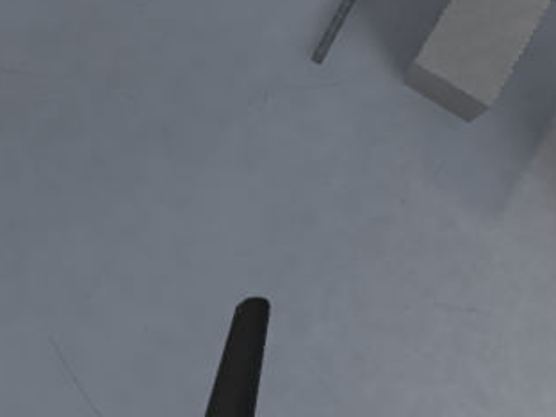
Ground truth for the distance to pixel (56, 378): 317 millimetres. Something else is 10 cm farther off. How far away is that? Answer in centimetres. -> 41.7
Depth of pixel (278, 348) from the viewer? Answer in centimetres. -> 30.8
